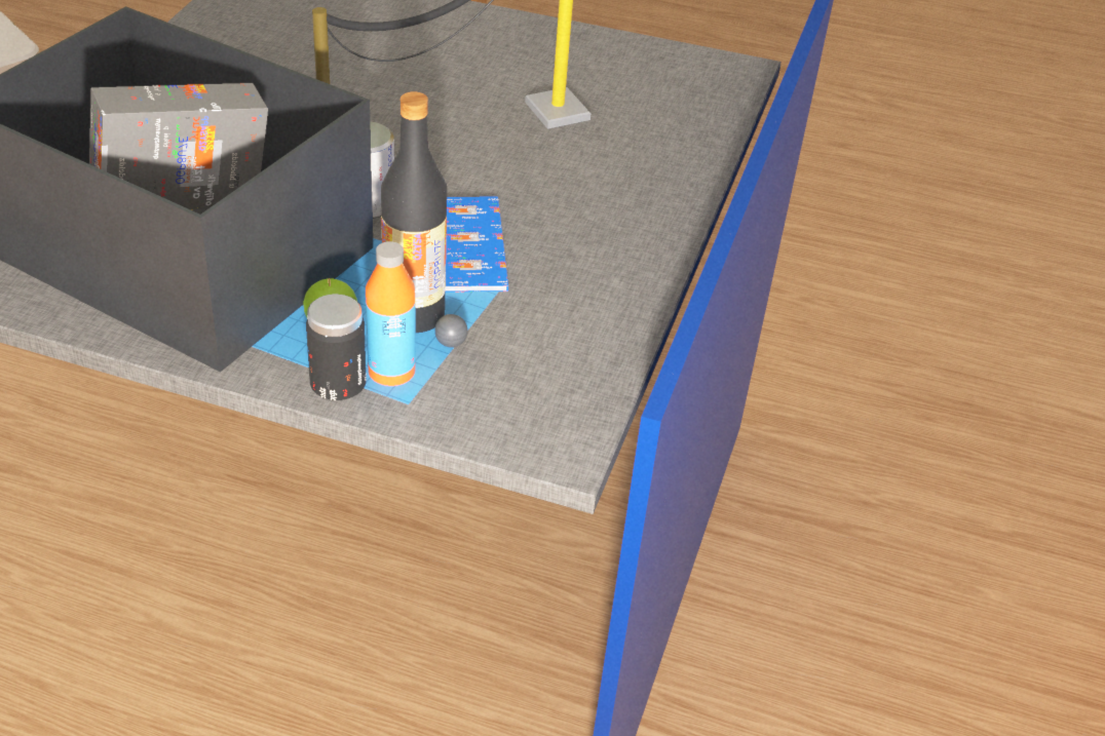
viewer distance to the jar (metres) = 1.54
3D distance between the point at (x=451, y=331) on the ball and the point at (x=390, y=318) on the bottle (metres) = 0.12
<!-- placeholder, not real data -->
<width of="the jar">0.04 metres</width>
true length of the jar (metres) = 0.12
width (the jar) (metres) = 0.06
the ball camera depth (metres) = 1.65
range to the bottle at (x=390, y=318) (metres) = 1.56
